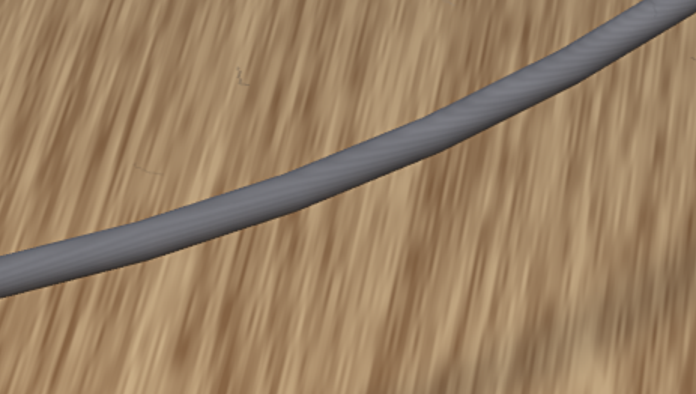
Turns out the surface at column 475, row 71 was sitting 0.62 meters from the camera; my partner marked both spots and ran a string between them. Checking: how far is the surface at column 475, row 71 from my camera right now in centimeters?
62

